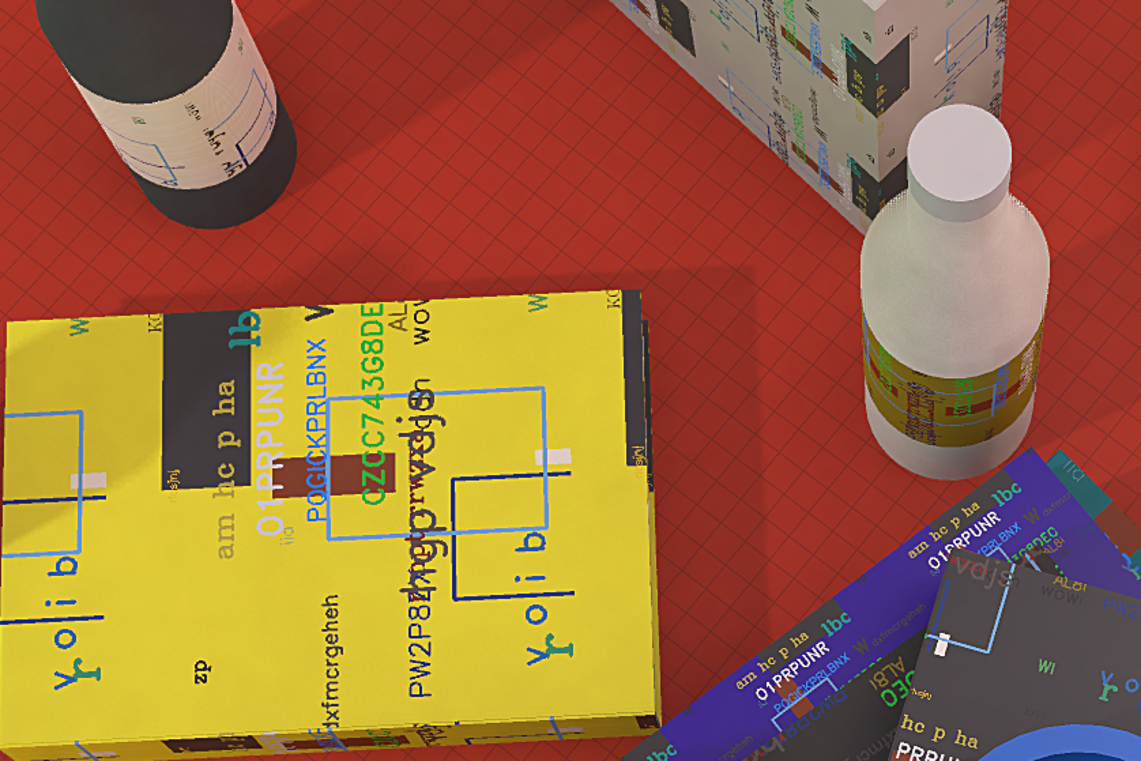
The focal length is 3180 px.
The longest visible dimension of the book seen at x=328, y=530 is 8.9 in.
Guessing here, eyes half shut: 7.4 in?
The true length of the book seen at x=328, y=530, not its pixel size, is 8.9 in.
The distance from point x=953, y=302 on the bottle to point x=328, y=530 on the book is 9.9 in.
